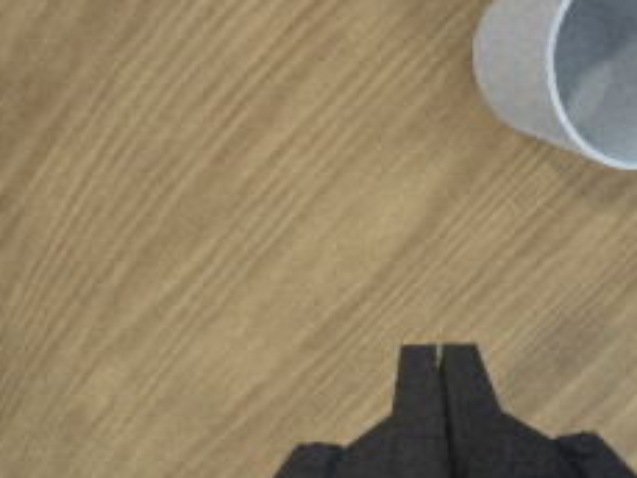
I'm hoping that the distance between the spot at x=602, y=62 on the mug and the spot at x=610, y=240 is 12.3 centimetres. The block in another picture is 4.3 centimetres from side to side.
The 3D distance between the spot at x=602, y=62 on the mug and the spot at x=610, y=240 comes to 11 centimetres.
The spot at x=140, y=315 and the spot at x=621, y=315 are 30.4 centimetres apart.
